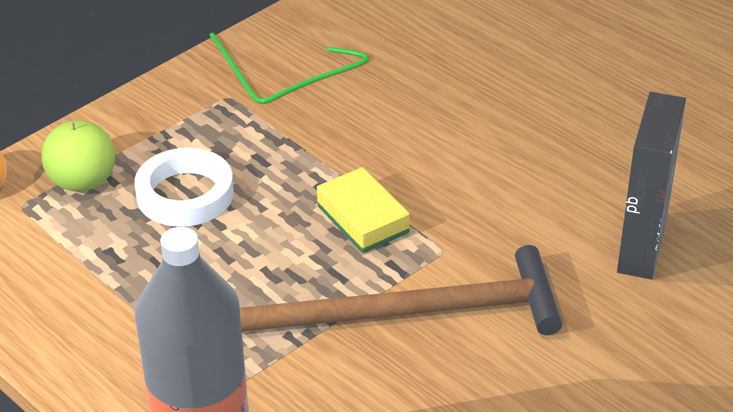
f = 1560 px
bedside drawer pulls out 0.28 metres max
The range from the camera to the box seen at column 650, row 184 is 1.6 metres.
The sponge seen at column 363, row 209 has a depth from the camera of 1.7 metres.
